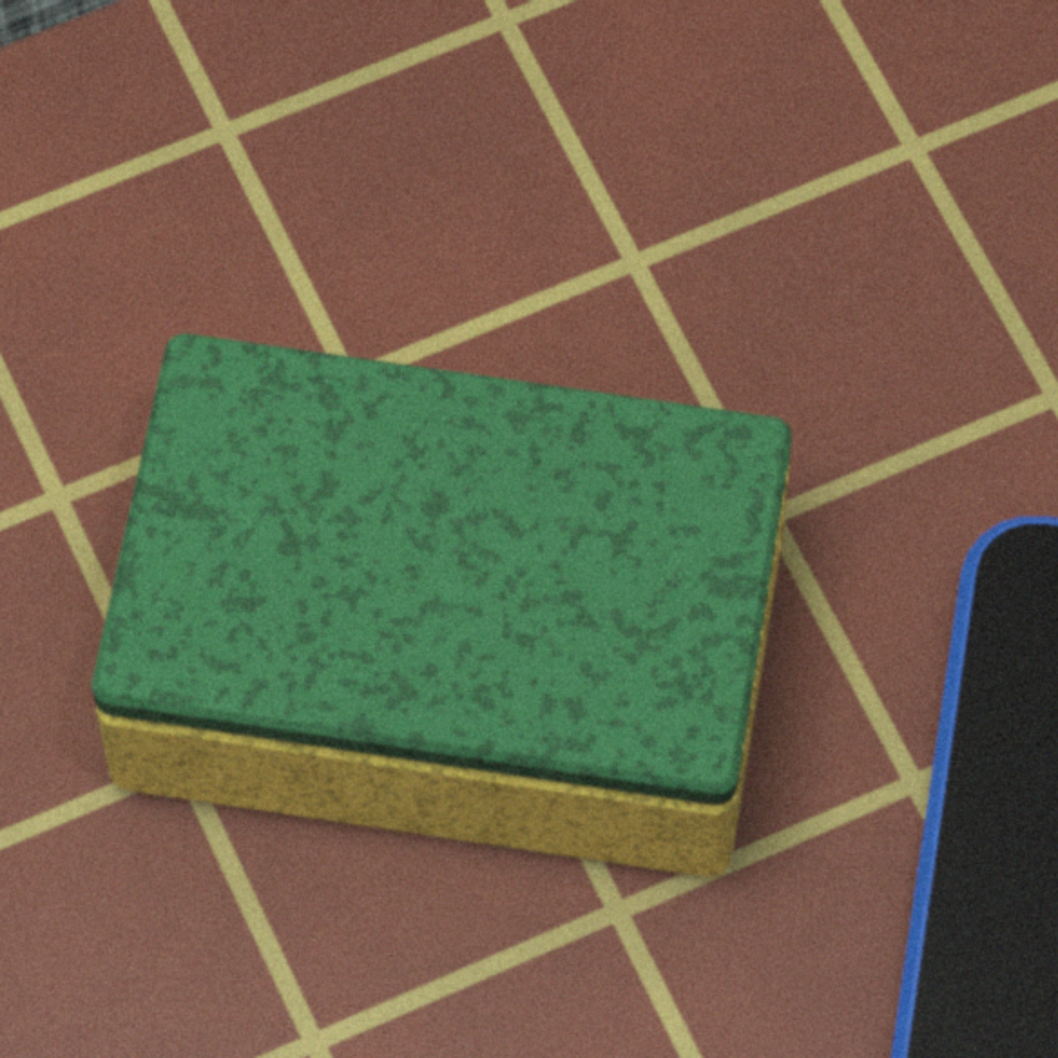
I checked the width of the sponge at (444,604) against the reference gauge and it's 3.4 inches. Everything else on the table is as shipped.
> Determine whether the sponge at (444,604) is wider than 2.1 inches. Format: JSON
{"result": true}
